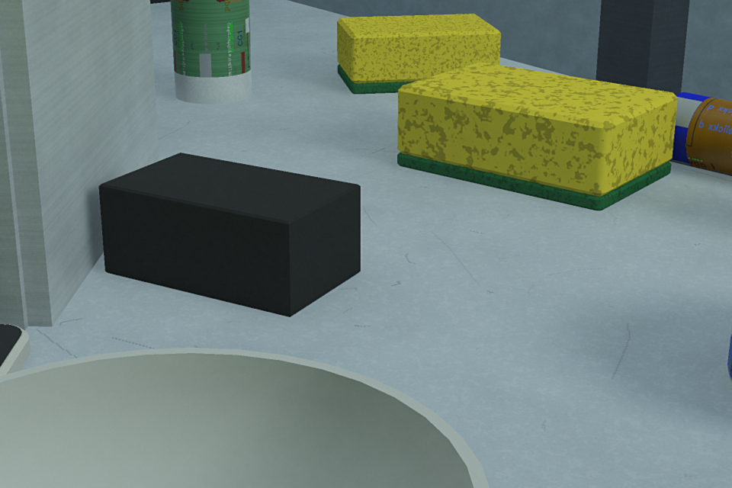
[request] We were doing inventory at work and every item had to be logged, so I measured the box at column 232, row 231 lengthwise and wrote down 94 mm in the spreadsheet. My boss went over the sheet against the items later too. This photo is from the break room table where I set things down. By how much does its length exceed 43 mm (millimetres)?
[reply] 51
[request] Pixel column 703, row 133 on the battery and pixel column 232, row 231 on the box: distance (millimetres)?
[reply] 245
